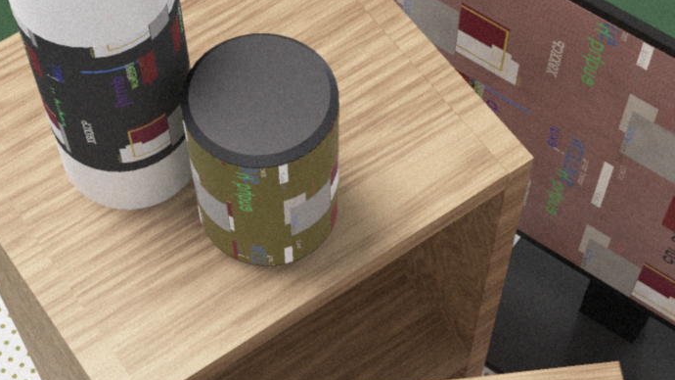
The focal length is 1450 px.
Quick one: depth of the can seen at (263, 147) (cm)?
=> roughly 65.7 cm
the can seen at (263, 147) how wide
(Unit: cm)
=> roughly 7.2 cm
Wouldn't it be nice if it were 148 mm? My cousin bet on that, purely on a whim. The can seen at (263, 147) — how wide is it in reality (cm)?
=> roughly 7.2 cm
